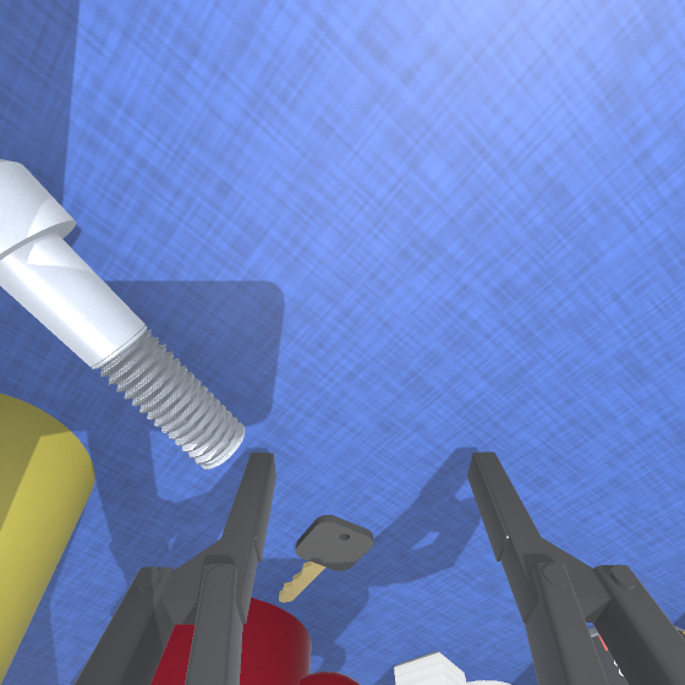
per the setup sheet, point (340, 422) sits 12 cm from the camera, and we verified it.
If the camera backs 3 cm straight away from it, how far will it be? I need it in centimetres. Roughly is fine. That comes to 15 cm.
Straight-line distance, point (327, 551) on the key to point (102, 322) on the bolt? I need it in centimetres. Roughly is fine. 11 cm
